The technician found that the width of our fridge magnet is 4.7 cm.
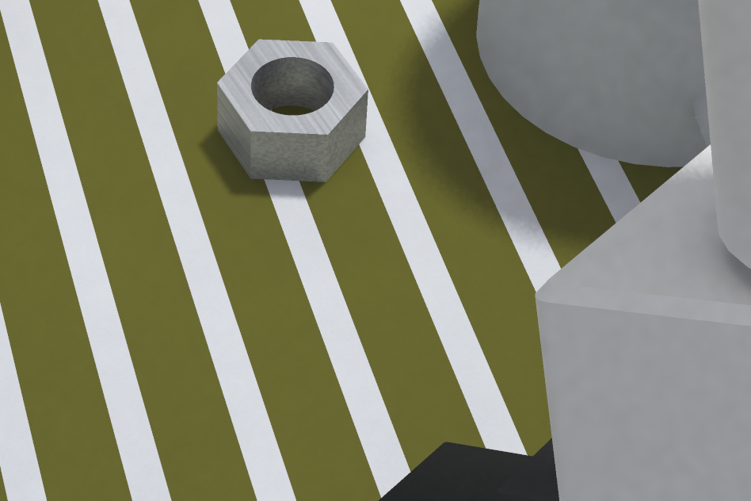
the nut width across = 3.6 cm
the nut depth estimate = 51.9 cm
